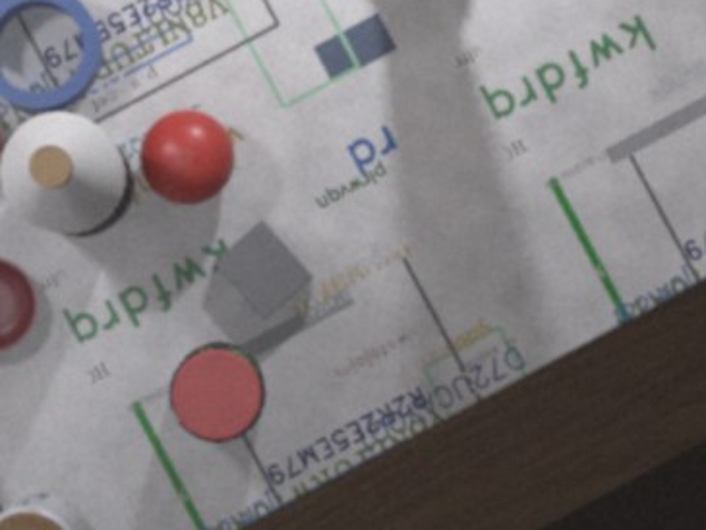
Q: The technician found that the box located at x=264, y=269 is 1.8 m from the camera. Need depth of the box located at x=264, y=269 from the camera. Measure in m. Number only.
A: 1.8
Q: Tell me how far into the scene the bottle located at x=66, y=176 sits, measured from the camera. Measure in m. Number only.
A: 1.51
